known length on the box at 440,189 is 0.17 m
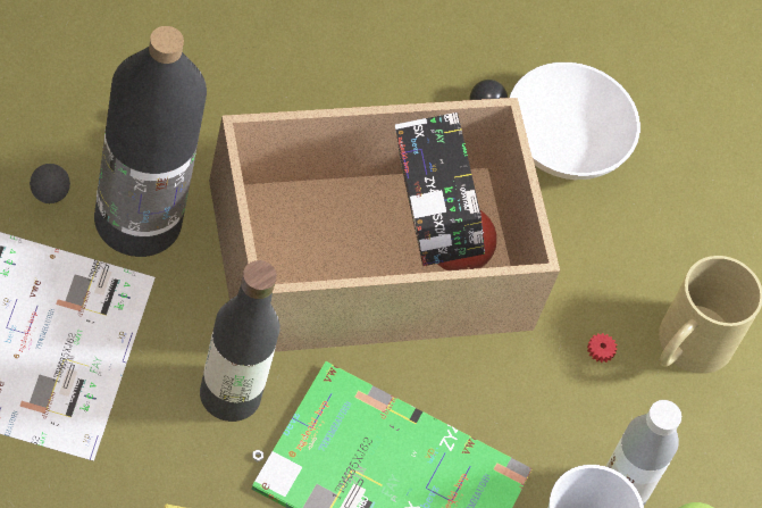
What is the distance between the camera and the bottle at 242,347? 2.85 m.
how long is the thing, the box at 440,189 0.17 m.
